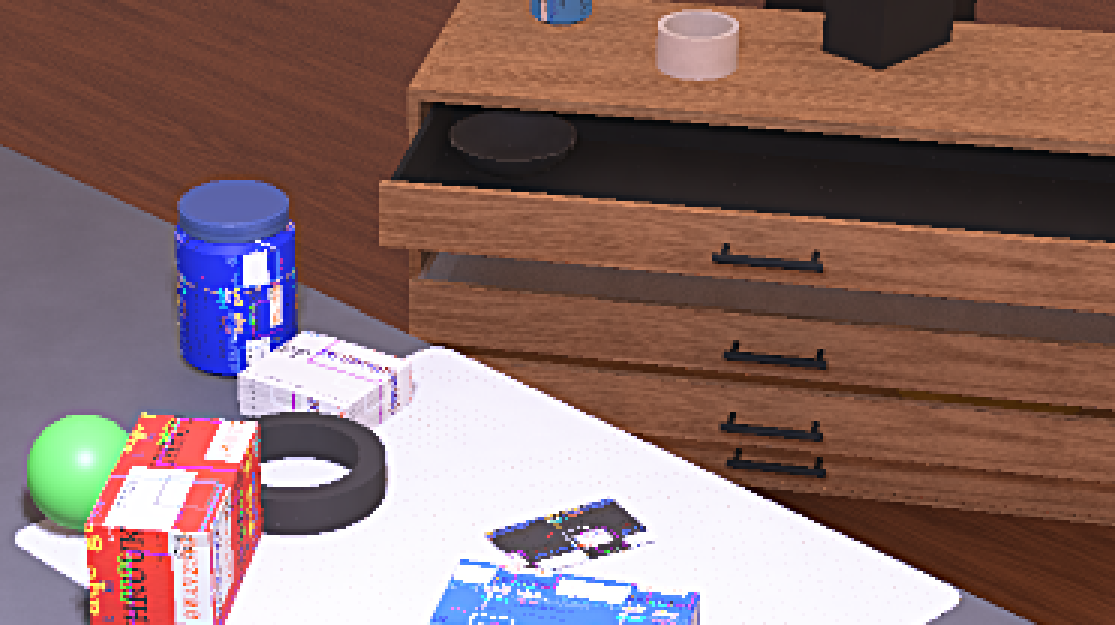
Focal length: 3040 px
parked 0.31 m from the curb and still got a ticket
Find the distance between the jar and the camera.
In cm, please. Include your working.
Actual size ≈ 11.9 cm
Edges: (231, 181), (240, 370)
Apparent size = √((240 - 231)² + (370 - 181)²) = 189 px
Depth = focal length · actual size / apparent size = 3040 · 11.9 / 189 = 191.4 cm
